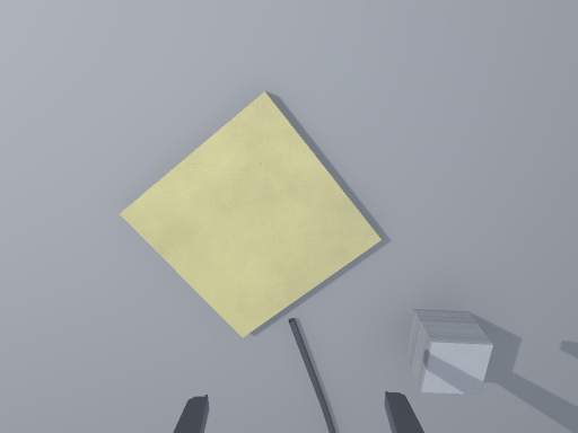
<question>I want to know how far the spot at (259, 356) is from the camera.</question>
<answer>265 millimeters</answer>
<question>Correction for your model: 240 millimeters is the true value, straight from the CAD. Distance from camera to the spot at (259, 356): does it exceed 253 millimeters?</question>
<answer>No</answer>
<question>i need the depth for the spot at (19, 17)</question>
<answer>180 millimeters</answer>
